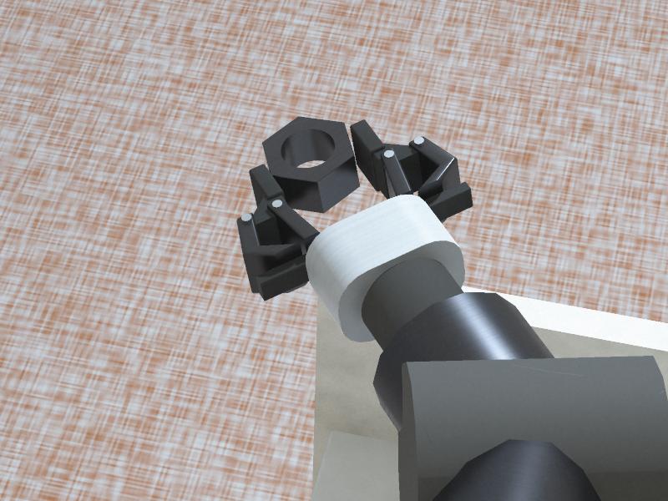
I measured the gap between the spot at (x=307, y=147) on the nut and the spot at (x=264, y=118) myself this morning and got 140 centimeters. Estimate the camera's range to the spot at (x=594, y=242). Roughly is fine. 232 centimeters
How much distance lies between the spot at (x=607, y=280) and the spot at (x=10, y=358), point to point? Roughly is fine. 60 centimeters
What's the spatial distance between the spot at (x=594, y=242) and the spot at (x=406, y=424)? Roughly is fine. 144 centimeters
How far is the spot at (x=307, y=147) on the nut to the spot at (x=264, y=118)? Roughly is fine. 140 centimeters
